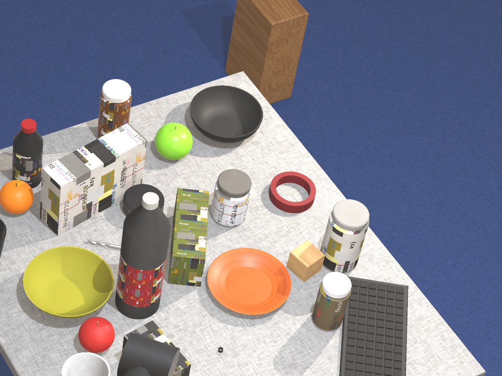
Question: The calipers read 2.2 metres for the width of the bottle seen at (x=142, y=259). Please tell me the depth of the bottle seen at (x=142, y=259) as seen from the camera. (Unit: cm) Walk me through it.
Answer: 2.2 metres can't be right, so I'll go by the picture.
Actual size ≈ 8.7 cm
Endpoints: (120, 252), (166, 258)
Size in pixels = sqrt((166 - 120)^2 + (258 - 252)^2) = 46 px
Focal length ≈ 1450 px
Distance from the camera = focal length * actual size / size in pixels = 1450 * 8.7 / 46 = 274.2 cm
